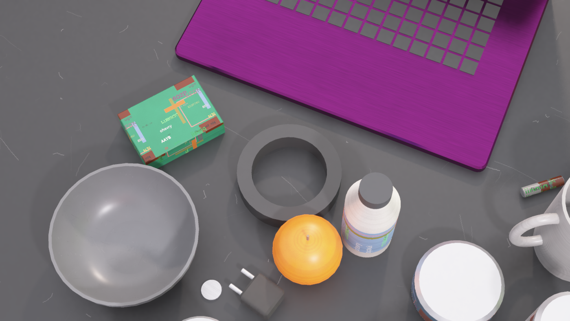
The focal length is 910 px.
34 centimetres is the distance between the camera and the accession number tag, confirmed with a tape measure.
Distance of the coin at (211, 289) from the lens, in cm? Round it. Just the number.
89
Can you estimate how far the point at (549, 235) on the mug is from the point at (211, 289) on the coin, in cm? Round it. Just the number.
33
